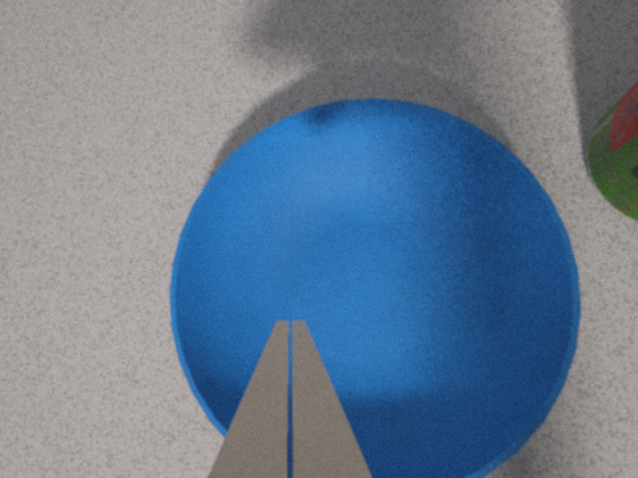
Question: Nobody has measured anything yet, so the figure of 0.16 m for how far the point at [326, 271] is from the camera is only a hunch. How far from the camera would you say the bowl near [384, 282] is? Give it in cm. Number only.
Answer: 24.6

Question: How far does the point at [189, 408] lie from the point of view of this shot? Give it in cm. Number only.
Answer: 25.2

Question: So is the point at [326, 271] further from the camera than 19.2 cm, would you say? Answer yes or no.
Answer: Yes

